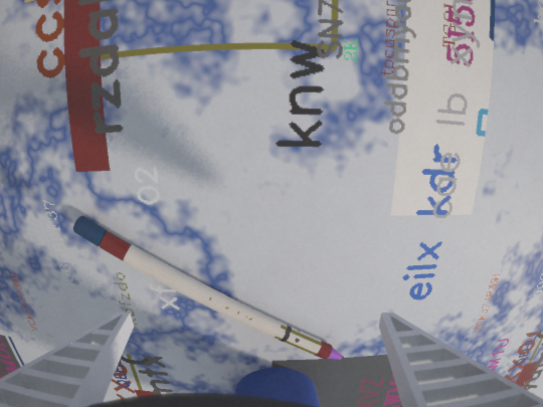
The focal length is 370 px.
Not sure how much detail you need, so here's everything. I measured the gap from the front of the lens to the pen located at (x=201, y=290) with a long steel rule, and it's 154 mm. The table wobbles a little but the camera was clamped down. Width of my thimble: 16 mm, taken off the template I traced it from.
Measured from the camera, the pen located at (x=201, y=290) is 154 mm away.
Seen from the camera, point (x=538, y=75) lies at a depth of 125 mm.
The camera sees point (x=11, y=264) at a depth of 159 mm.
